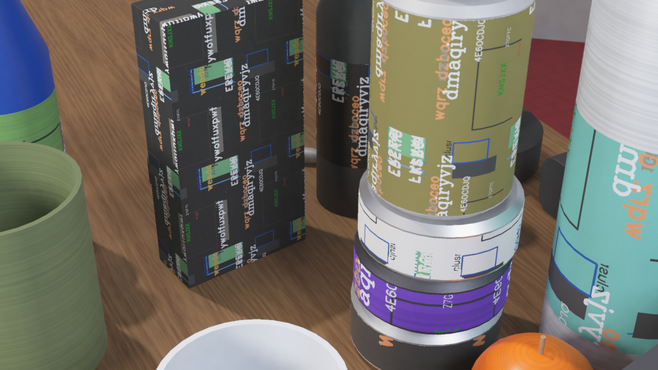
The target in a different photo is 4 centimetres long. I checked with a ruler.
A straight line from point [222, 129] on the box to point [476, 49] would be 18.4 centimetres long.
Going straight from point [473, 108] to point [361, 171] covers 20.8 centimetres.
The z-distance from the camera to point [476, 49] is 41.3 centimetres.
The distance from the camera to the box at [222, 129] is 54.6 centimetres.
